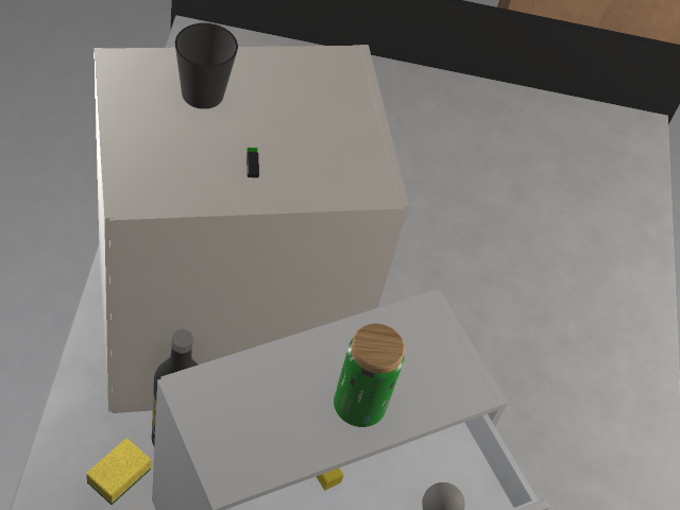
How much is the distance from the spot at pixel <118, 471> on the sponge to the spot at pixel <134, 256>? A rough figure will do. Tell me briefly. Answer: Estimated: 42 cm.
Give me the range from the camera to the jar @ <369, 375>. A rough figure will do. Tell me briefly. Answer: Approximately 145 cm.
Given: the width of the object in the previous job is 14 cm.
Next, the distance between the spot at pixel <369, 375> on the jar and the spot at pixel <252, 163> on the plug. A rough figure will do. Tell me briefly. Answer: ~35 cm
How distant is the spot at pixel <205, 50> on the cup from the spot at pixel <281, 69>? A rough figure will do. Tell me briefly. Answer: roughly 13 cm
